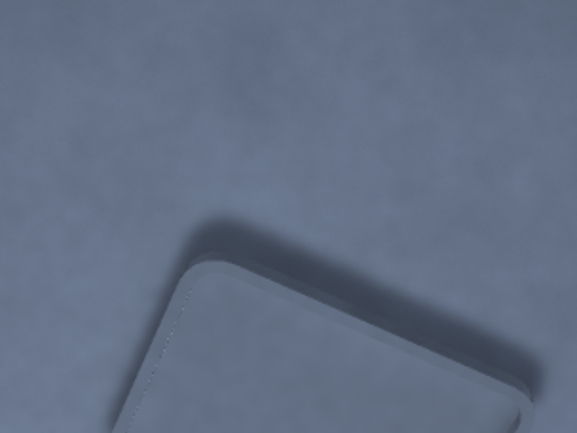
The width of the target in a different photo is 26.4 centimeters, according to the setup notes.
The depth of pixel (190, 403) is 41.5 centimeters.
